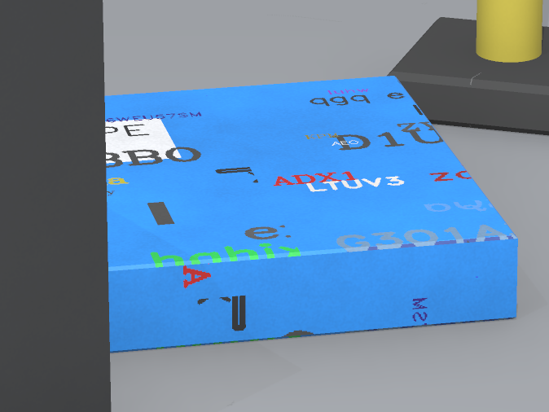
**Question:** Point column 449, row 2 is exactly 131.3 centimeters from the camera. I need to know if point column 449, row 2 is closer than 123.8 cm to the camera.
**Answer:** nope

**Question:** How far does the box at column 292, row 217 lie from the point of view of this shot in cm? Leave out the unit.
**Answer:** 103.7

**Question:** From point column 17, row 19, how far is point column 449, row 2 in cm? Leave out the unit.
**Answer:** 44.6

